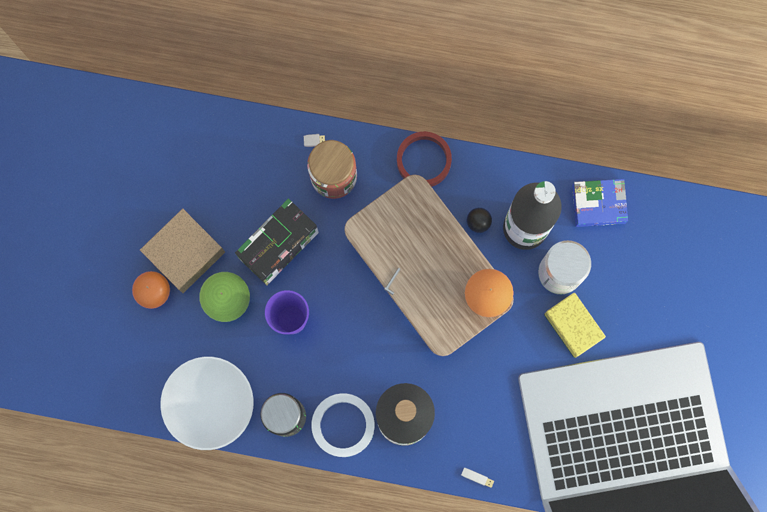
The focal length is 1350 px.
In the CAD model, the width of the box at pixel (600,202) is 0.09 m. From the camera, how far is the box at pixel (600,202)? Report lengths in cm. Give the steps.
True size = 9.0 cm (given)
Endpoints: (574, 204), (626, 201)
Apparent size = sqrt((626 - 574)^2 + (204 - 201)^2) = 52 px
Distance from the camera = focal length * true size / apparent size = 1350 * 9.0 / 52 = 233.7 cm
